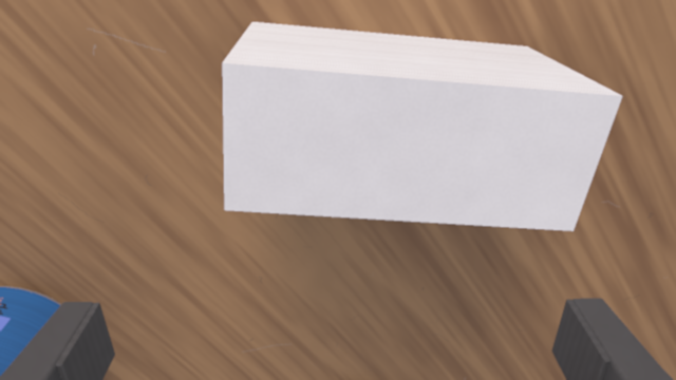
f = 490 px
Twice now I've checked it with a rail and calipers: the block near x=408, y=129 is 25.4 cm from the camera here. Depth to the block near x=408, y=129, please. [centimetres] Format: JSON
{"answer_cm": 25.4}

